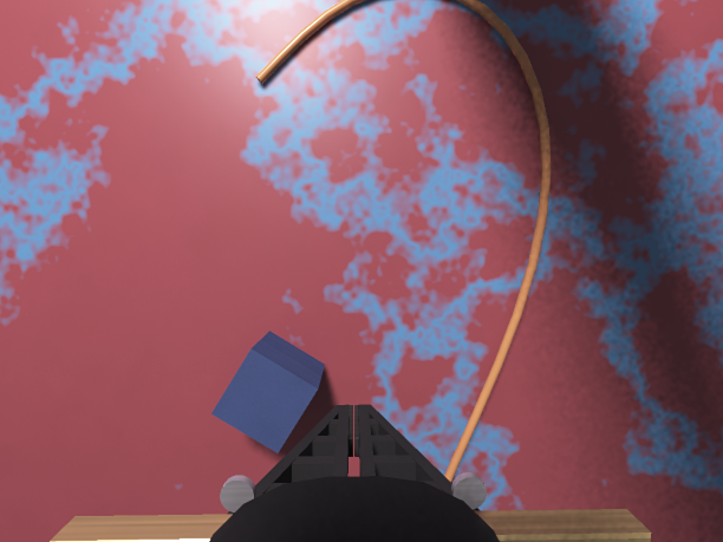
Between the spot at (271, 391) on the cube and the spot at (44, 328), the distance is 13 centimeters.
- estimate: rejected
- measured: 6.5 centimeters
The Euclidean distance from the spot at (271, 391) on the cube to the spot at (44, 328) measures 6.5 centimeters.
